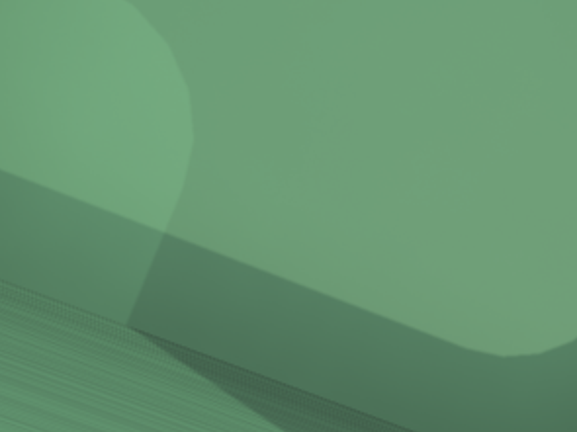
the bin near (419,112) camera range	8 in
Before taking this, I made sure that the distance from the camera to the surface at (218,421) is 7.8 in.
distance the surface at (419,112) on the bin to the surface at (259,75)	1.3 in
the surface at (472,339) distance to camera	8.6 in
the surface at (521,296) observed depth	8.5 in
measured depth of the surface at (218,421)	7.8 in
